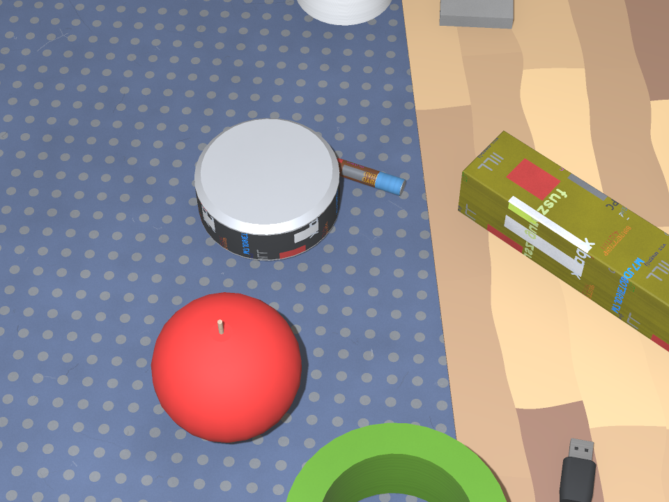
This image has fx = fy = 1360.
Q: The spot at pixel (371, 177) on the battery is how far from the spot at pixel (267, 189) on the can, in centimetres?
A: ~7.1 cm
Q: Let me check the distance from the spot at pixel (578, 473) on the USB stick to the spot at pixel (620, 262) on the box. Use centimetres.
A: ~11.9 cm
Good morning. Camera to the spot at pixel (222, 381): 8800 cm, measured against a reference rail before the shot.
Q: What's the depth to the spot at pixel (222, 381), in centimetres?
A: About 68 cm, going by the photo. Is 8800 cm a typo?
